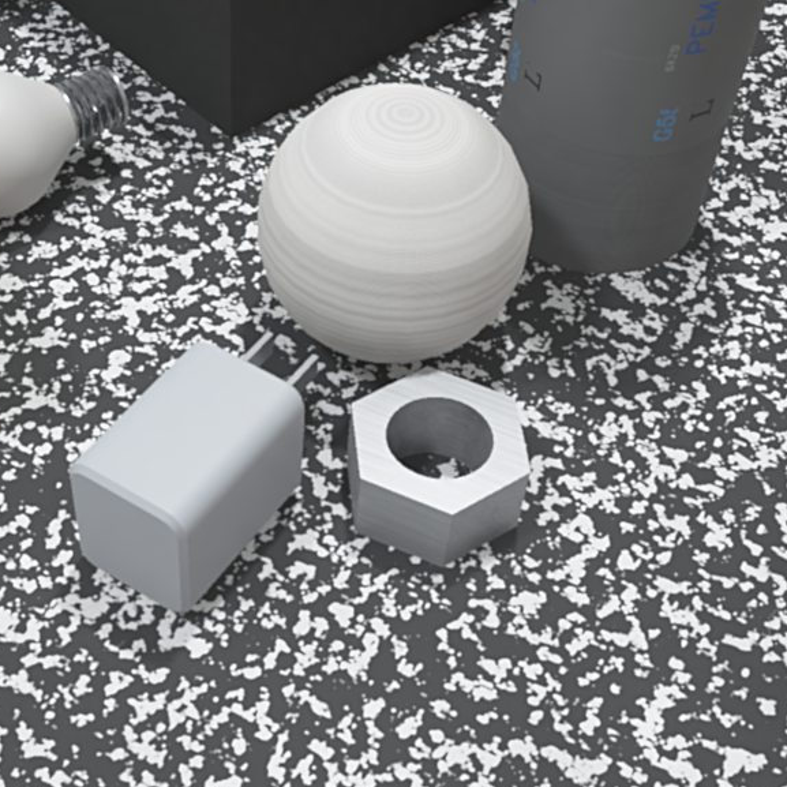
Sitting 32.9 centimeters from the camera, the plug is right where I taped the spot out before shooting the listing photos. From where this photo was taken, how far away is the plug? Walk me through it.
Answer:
Depth ≈ 32.9 cm, as given
Answer: 32.9 cm
